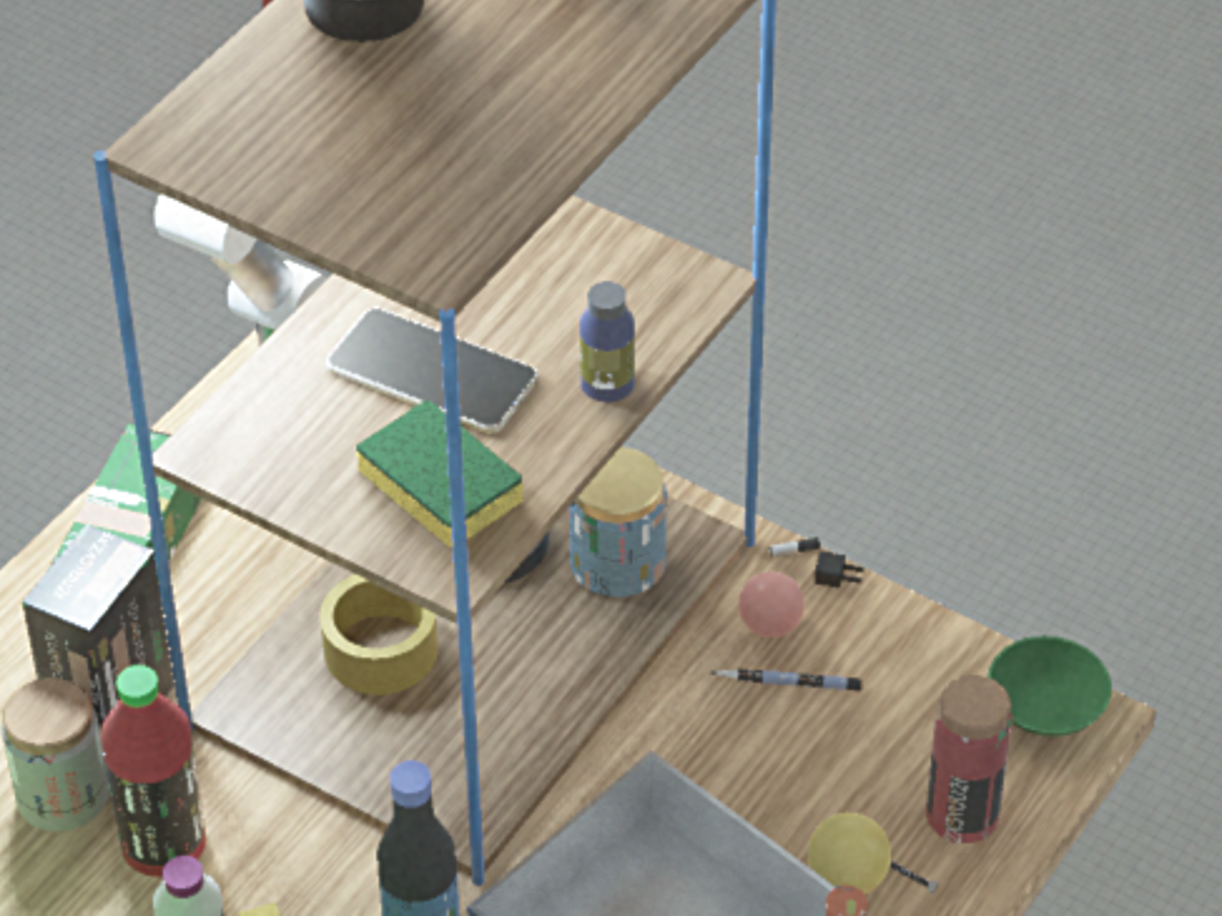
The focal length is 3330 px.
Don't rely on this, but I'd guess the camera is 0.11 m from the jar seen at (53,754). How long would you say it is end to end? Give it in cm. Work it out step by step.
Depth ≈ 267.6 cm
Opposite edges: (40, 682), (70, 829)
Apparent size = √((70 − 40)² + (829 − 682)²) = 150 px
Physical size = depth × apparent size ÷ focal length = 267.6 × 150 ÷ 3330 = 12.1 cm
